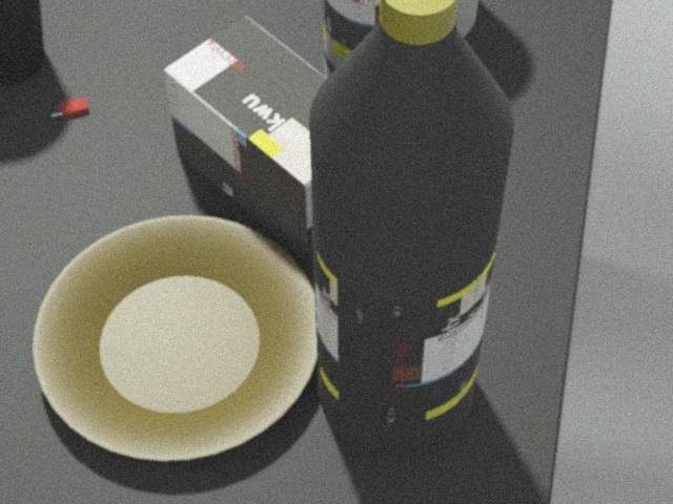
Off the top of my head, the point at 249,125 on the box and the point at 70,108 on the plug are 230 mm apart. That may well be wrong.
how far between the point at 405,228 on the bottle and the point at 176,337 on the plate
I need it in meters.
0.255 m.

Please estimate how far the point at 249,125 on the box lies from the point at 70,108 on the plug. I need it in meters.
0.163 m.

